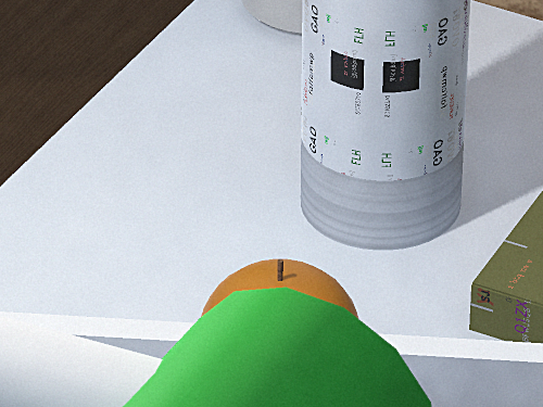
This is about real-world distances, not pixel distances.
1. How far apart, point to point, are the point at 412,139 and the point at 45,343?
Roughly 93.4 cm in a straight line.
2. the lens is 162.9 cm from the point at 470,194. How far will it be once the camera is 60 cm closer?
That comes to 102.9 cm.
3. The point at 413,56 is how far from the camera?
The depth is 153.1 cm.
